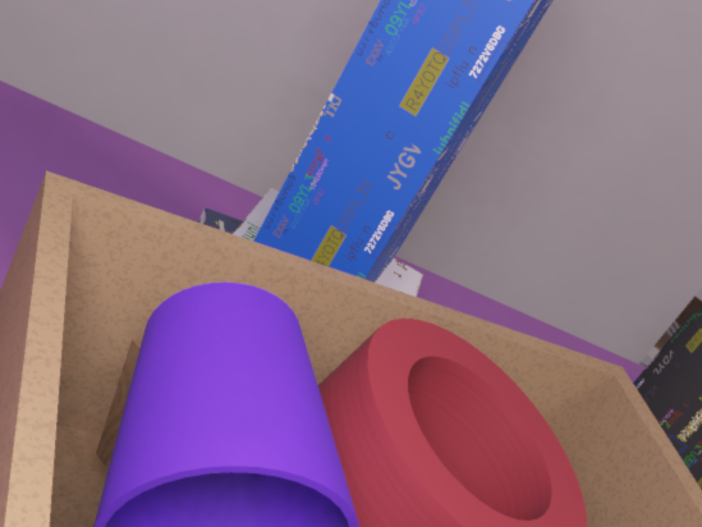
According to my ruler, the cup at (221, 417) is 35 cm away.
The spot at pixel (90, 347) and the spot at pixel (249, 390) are 19.2 cm apart.
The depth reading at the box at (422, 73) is 56.1 cm.
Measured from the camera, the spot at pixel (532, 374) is 59.9 cm away.
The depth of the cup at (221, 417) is 35 cm.
